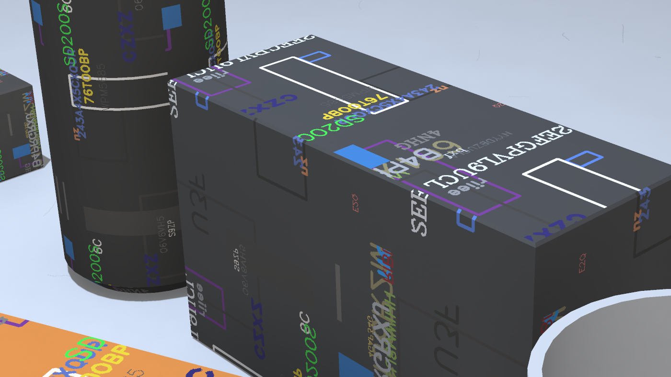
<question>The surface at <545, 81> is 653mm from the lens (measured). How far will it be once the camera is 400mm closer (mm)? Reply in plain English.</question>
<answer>That comes to 253mm.</answer>
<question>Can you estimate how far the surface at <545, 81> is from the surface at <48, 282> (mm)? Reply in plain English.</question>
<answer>Between the surface at <48, 282> and the surface at <545, 81>, the distance is 275mm.</answer>
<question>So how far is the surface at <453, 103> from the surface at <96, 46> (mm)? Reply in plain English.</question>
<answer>As the crow flies, the surface at <453, 103> to the surface at <96, 46> is 122mm.</answer>
